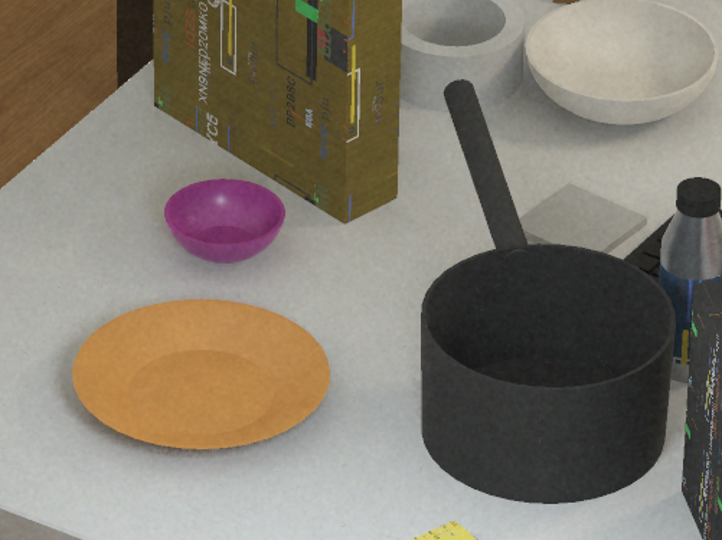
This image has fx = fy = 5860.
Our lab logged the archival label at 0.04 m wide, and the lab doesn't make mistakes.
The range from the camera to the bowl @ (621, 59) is 4.32 m.
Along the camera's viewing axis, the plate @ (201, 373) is 3.99 m out.
